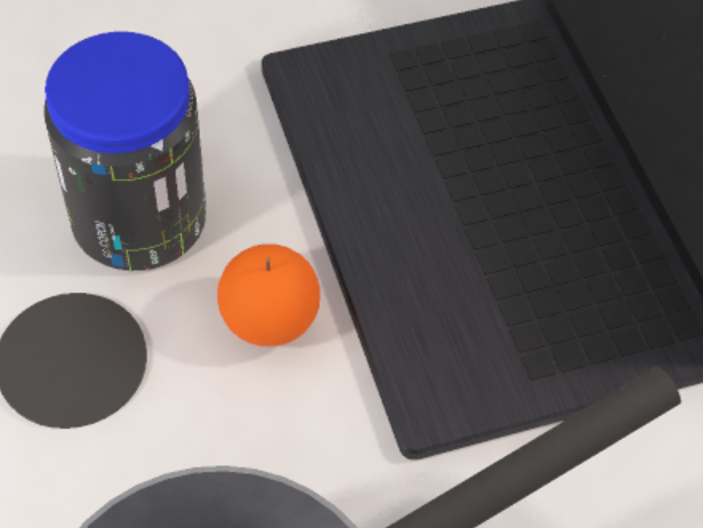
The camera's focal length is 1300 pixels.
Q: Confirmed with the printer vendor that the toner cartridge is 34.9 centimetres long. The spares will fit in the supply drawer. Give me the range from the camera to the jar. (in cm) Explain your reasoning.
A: Physical size ≈ 8.2 cm
Endpoints: (54, 160), (198, 142)
Apparent size = √((198 − 54)² + (160 − 142)²) = 145 px
Distance from the camera = focal length × physical size ÷ apparent size = 1300 × 8.2 ÷ 145 = 73.5 cm
